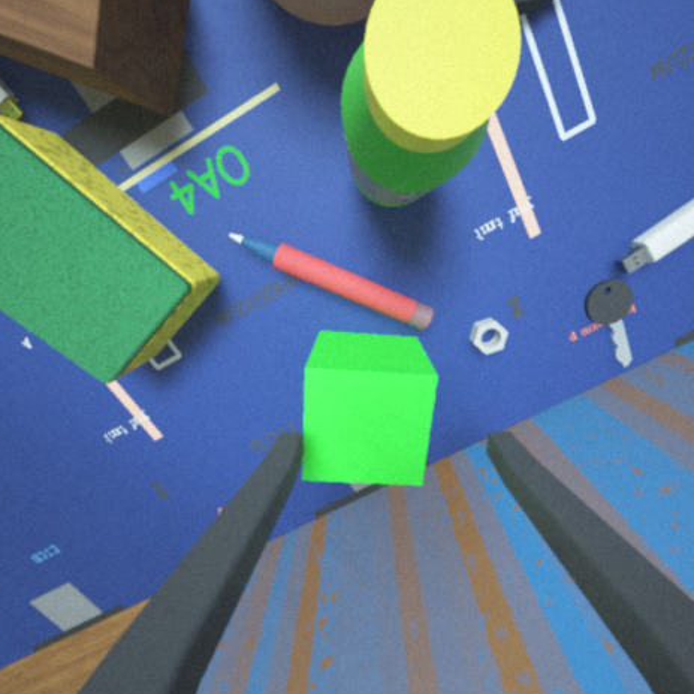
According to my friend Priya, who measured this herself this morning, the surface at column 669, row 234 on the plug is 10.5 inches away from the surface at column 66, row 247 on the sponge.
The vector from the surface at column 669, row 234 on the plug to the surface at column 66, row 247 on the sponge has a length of 10.5 inches.
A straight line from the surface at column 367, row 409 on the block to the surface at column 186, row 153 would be 5.7 inches long.
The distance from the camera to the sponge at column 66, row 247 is 5.5 inches.
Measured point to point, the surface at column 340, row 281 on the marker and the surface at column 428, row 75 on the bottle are 4.1 inches apart.
